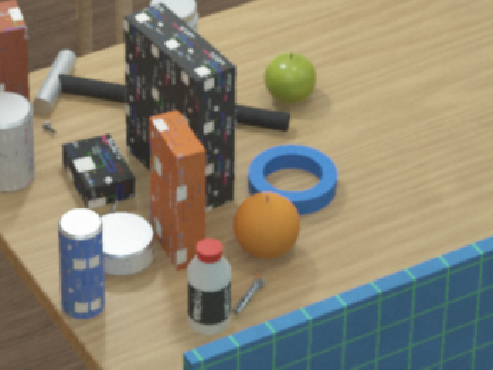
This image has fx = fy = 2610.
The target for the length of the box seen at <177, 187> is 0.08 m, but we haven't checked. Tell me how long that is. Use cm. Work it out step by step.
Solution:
Depth ~ 316.4 cm
Edges: (177, 111), (177, 270)
Span in the image = 270 - 111 = 159 px
Physical span = depth * span in the image / focal length = 316.4 * 159 / 2610 = 19.3 cm
